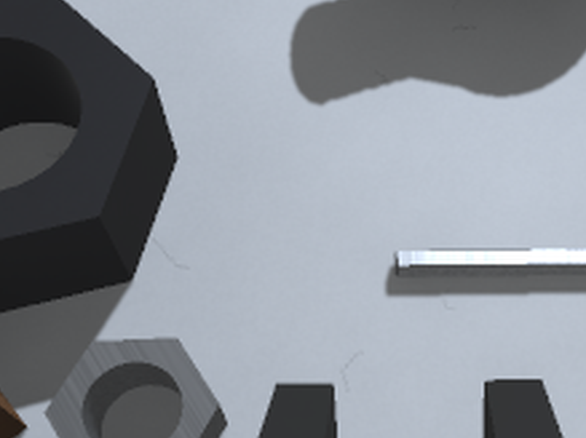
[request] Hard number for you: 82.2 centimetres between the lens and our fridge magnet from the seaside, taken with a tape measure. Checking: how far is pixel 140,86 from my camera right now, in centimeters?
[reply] 12.9
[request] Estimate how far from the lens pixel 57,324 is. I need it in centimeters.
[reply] 13.5
